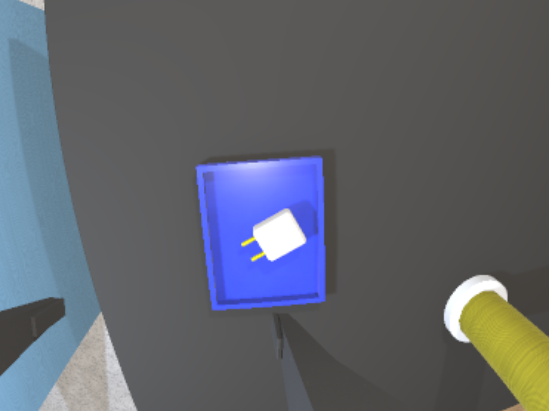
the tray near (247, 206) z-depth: 388 mm.
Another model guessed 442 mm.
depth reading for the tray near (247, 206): 388 mm.
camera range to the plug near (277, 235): 374 mm.
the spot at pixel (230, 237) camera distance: 395 mm.
